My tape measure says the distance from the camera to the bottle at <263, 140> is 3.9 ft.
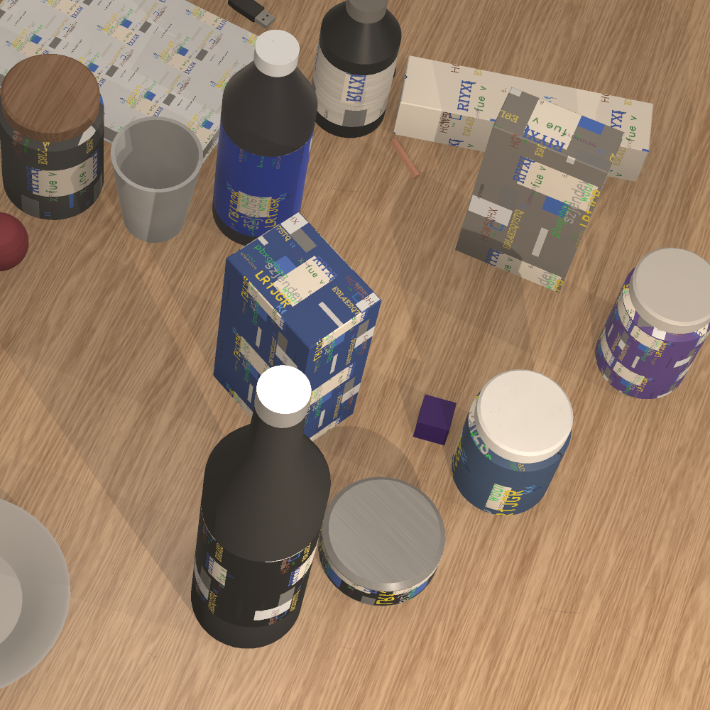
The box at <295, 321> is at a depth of 3.6 ft.
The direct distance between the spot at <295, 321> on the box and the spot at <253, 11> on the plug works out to 1.2 ft.
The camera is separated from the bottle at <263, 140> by 3.9 ft.
